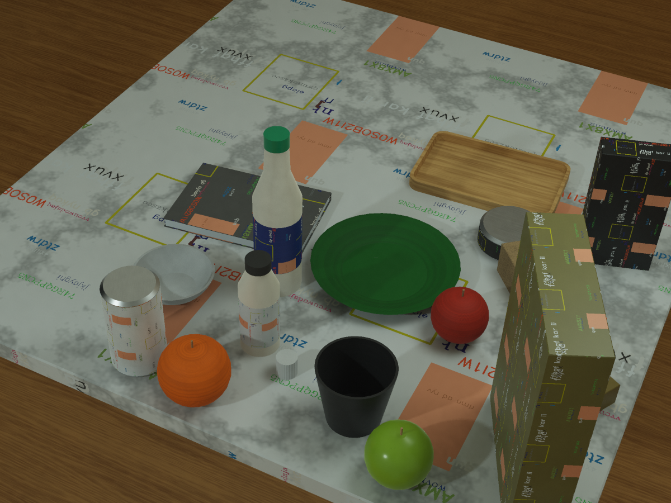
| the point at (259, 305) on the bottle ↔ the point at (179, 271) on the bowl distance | 196 millimeters |
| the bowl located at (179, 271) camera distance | 1355 millimeters |
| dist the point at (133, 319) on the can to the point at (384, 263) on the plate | 365 millimeters |
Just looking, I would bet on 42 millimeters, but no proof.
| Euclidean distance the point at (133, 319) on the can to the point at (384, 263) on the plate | 365 millimeters |
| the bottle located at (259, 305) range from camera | 1199 millimeters |
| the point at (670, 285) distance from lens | 1369 millimeters |
